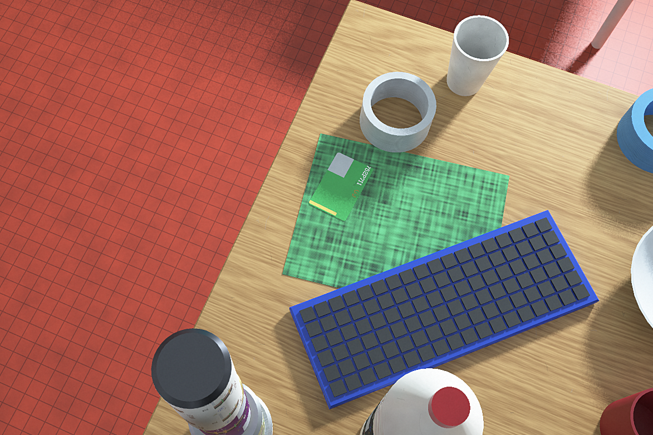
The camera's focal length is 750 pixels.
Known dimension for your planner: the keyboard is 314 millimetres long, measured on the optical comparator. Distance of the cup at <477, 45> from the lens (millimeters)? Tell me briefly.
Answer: Depth: 891 millimeters.
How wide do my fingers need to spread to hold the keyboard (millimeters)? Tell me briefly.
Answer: 113 millimeters wide.
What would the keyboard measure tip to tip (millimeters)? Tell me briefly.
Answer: Based on your figure, 314 millimeters.
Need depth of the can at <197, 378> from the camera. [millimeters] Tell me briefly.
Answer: Depth: 428 millimeters.
